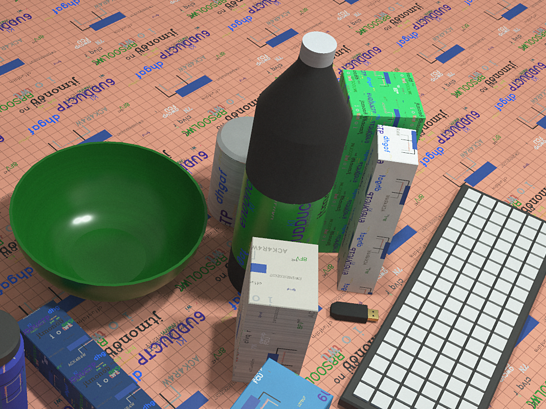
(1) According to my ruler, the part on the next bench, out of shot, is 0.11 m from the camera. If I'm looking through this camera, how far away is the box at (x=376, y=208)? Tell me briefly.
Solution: I'd estimate 0.958 m.
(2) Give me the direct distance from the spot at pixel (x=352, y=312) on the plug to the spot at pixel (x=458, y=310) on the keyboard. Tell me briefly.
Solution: Around 0.113 m.
